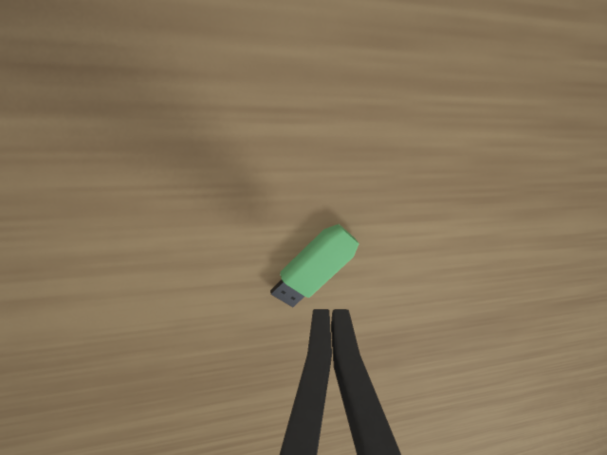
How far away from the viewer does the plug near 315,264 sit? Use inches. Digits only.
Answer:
5.4
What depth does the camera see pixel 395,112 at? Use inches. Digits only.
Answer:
4.7
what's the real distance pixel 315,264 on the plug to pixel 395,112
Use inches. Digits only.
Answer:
2.7
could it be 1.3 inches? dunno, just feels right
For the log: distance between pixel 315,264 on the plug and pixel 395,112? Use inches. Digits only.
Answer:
2.7
